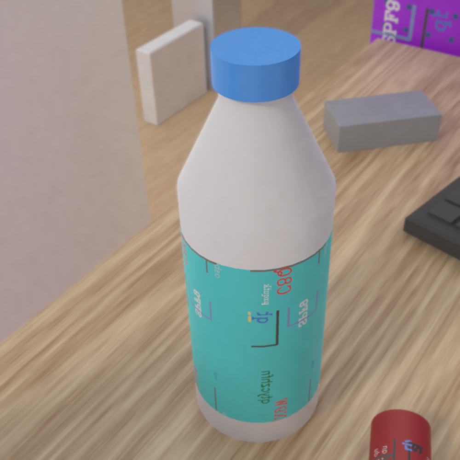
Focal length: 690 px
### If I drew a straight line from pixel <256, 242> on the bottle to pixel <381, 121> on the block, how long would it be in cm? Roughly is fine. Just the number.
28

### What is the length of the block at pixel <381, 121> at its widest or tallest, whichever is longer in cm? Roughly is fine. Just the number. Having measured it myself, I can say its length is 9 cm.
9

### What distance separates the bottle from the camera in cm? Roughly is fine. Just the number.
25

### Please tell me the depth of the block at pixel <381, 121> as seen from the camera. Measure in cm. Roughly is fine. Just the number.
52

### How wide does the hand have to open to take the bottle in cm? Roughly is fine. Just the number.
6

